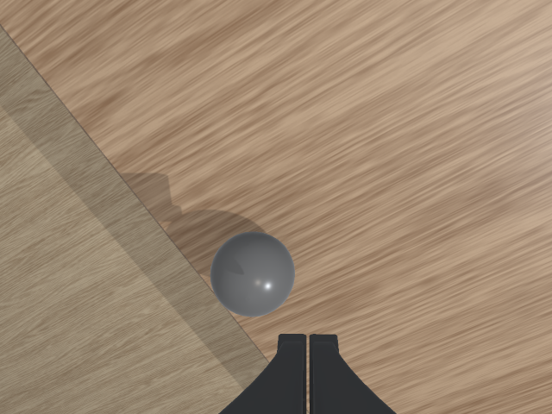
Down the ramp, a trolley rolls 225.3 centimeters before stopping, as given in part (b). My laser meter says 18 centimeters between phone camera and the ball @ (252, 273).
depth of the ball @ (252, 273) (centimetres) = 18
